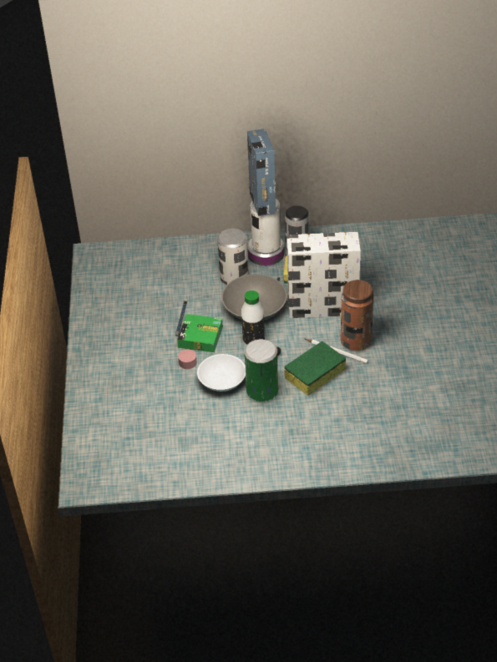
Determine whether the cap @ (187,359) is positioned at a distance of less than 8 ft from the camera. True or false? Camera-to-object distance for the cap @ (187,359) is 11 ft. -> False
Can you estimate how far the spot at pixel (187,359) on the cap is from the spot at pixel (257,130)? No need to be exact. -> 2 ft
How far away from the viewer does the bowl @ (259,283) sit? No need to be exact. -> 12 ft
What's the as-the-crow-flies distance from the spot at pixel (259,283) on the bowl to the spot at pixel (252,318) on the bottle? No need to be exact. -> 1 ft
